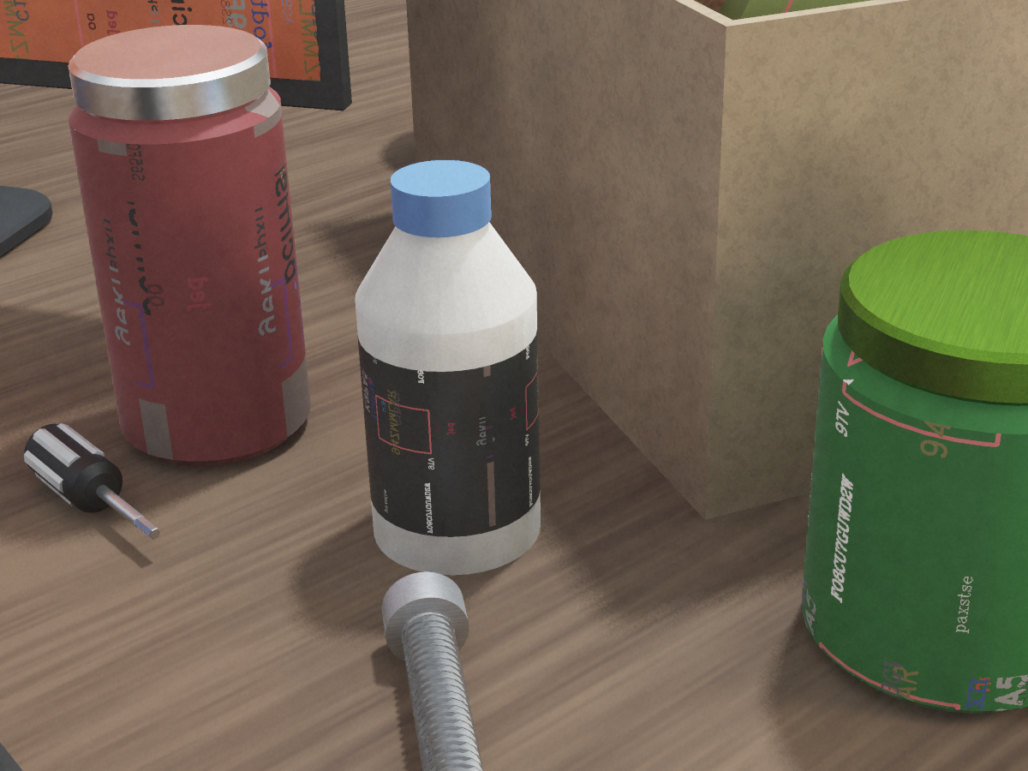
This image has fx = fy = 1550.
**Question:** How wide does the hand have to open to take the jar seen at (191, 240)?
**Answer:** About 6.9 cm across.

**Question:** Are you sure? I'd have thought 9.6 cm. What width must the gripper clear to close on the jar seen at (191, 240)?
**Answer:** I'd say 6.9 cm.

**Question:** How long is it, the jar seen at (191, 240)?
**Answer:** It's 15.6 cm long.

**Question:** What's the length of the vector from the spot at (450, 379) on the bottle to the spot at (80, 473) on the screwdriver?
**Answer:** It comes to 14.5 cm.

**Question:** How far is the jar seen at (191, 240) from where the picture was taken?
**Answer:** About 51.7 cm.

